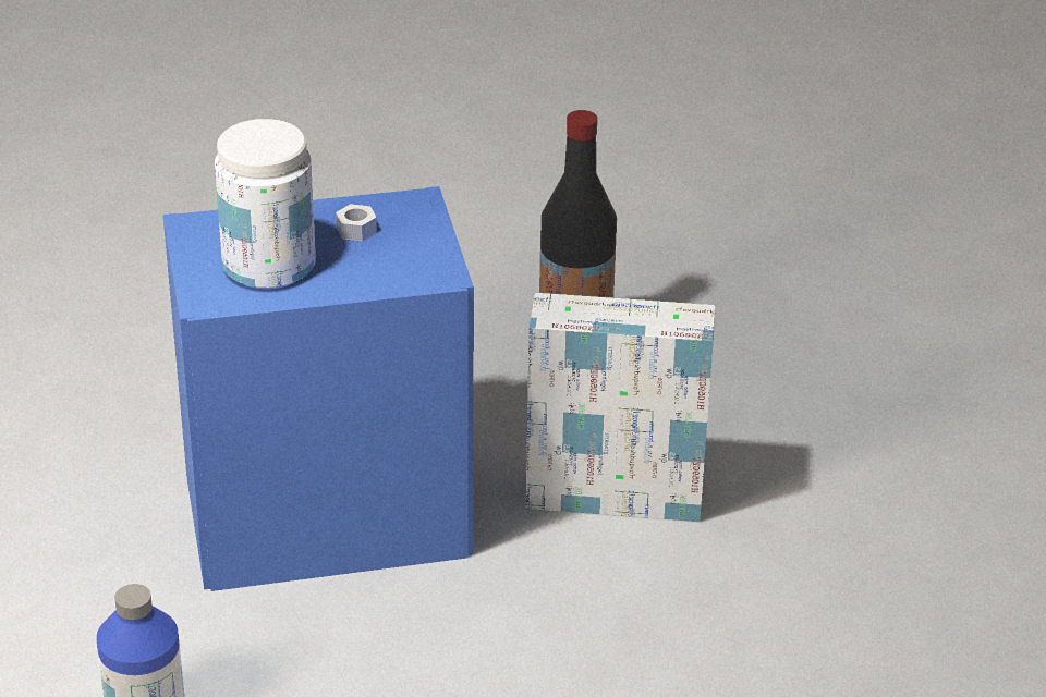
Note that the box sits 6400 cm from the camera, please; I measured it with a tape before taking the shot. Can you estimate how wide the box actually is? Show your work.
6400 cm can't be right, so I'll go by the picture.
Depth ≈ 221.3 cm
Edges: (528, 401), (707, 413)
Apparent span = √((707 − 528)² + (413 − 401)²) = 179 px
Focal length ≈ 2380 px
Physical span = depth × apparent span ÷ focal length = 221.3 × 179 ÷ 2380 = 16.6 cm
